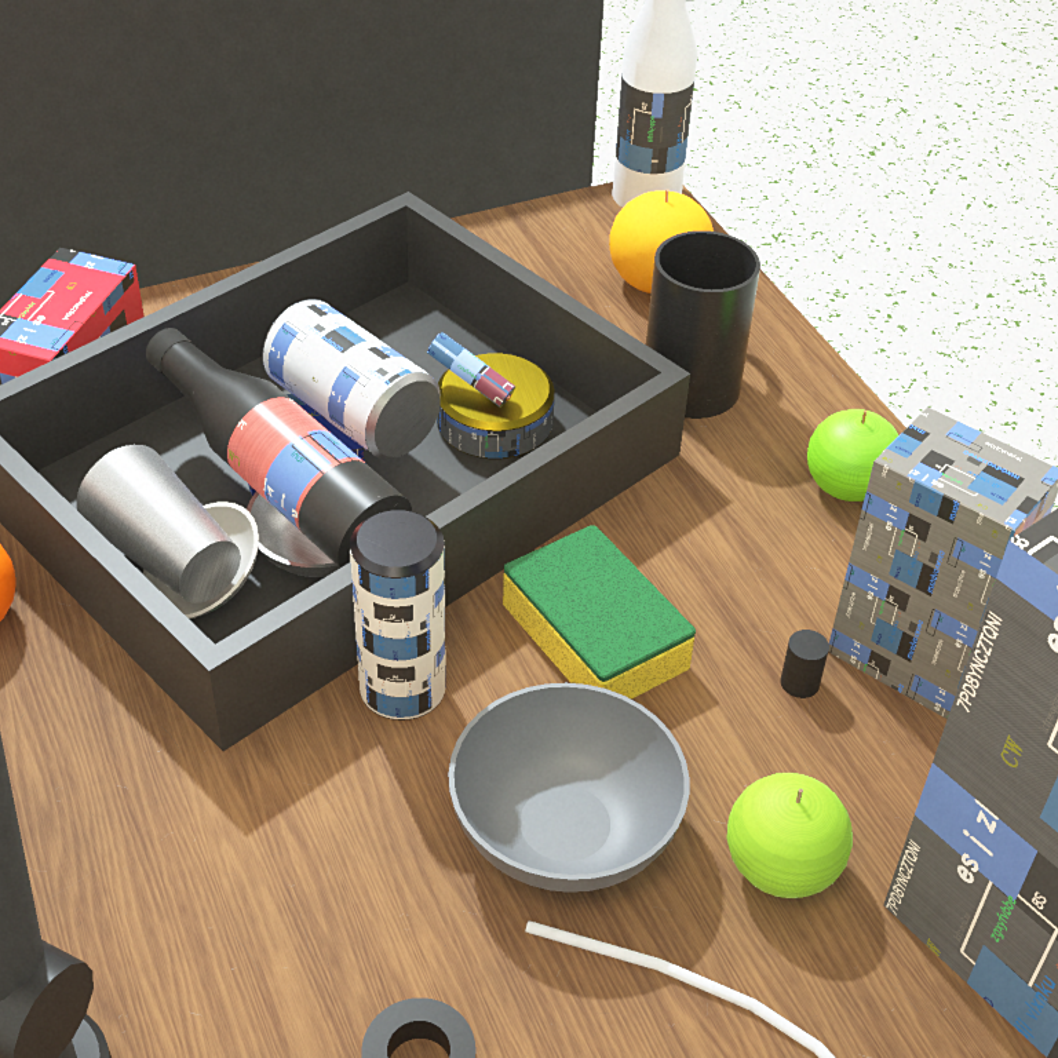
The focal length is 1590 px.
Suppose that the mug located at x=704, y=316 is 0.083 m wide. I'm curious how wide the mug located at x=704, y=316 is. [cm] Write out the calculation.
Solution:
Real size ≈ 8.3 cm, as given
So the width is 8.3 cm.
